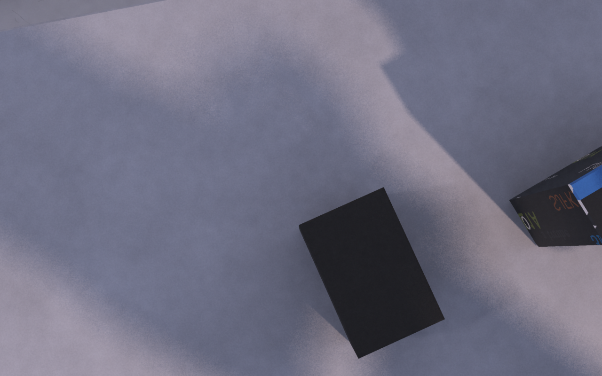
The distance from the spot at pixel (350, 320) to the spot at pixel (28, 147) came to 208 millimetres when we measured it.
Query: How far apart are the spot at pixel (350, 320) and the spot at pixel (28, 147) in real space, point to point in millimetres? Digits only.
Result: 208
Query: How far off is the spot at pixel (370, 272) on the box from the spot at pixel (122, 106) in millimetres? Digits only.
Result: 174
